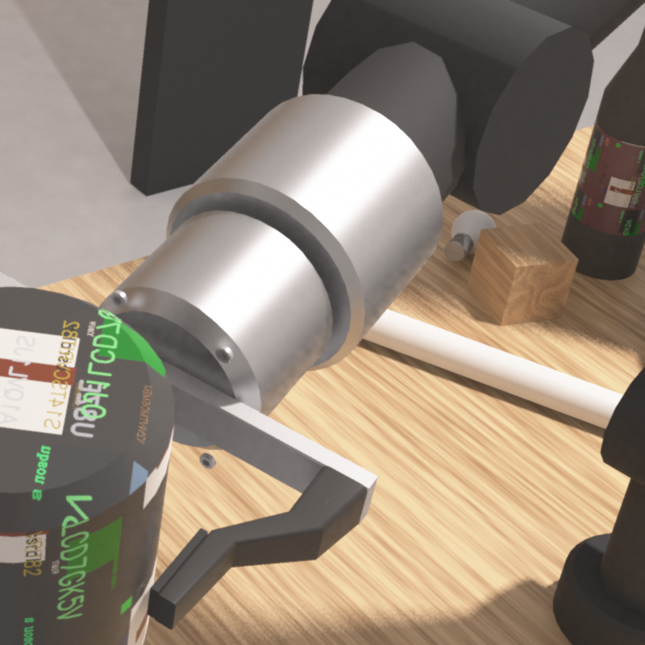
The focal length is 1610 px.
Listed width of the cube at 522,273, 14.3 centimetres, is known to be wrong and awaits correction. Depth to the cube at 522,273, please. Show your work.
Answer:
Actual size ≈ 7.8 cm
Opposite edges: (468, 280), (576, 268)
Size in pixels = sqrt((576 - 468)^2 + (280 - 268)^2) = 109 px
Depth = focal length * actual size / size in pixels = 1610 * 7.8 / 109 = 115.2 cm
